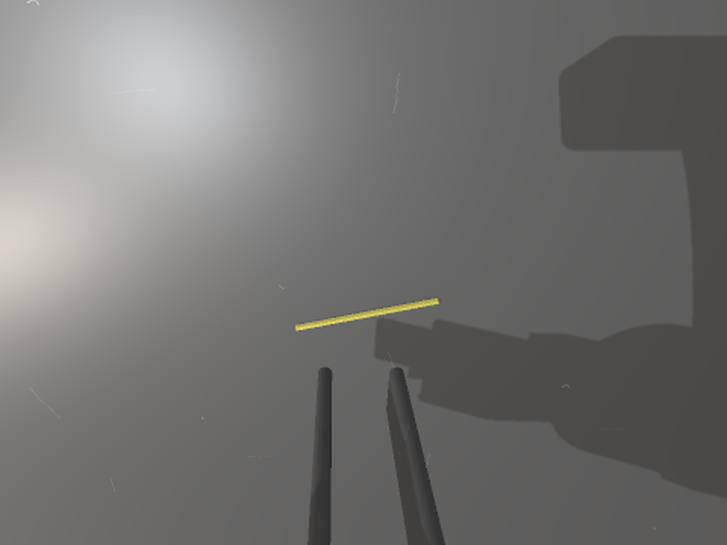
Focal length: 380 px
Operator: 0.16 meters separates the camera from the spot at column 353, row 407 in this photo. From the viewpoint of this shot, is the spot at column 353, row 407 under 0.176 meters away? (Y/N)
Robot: Y
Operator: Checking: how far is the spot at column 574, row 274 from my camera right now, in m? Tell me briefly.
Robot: 0.136 meters from the camera.
